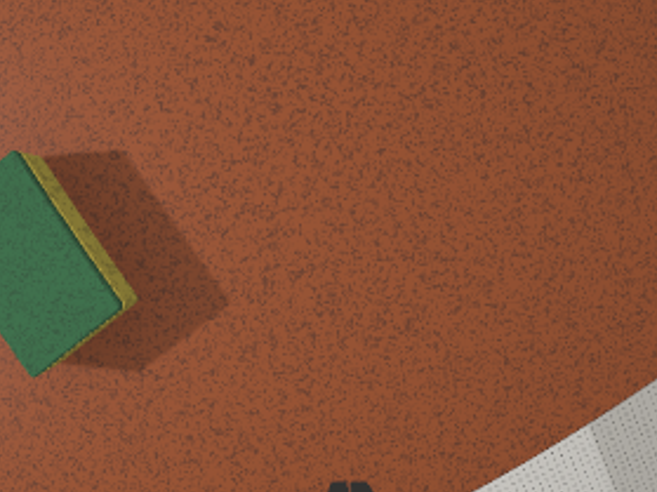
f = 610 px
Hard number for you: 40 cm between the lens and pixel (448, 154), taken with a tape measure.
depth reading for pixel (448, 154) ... 40 cm
